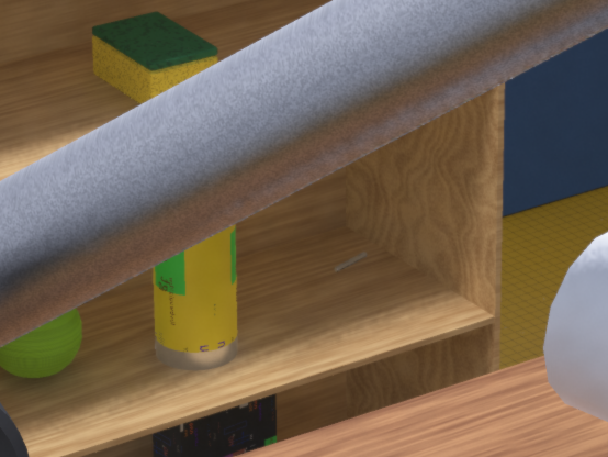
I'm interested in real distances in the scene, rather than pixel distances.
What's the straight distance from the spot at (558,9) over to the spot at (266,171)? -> 12 cm.
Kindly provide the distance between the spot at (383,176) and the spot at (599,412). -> 147 cm.
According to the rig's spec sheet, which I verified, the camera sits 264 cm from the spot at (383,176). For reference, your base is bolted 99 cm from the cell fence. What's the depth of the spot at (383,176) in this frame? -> 264 cm.
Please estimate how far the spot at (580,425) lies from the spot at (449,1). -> 39 cm.
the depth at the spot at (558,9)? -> 112 cm.
